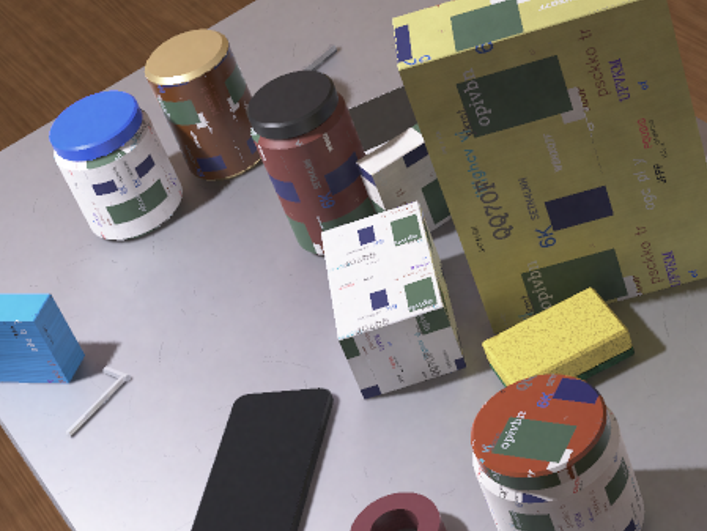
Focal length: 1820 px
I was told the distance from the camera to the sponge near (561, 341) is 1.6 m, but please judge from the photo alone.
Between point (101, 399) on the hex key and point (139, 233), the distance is 0.19 m.
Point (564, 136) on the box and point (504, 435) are 0.22 m apart.
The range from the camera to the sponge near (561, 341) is 1.22 m.
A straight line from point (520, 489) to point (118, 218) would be 0.55 m long.
